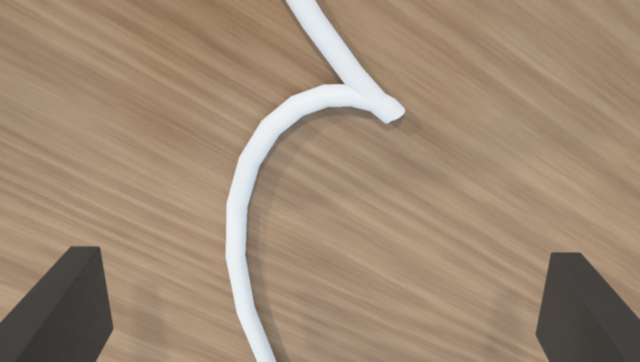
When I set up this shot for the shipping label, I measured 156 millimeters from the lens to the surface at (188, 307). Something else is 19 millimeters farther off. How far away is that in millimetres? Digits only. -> 175
